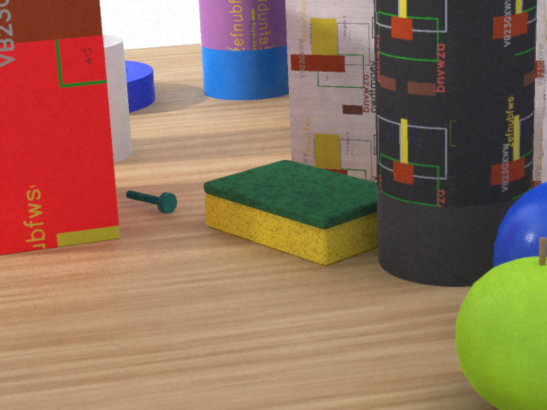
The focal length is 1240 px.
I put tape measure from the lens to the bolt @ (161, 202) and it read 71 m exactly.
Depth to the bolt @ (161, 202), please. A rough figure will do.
About 71 cm, going by the photo. Is 71 m a typo?
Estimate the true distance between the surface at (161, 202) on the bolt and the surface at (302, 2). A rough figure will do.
roughly 15 cm
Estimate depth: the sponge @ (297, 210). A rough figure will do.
roughly 63 cm
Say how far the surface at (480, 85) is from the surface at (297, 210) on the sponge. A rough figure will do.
roughly 12 cm
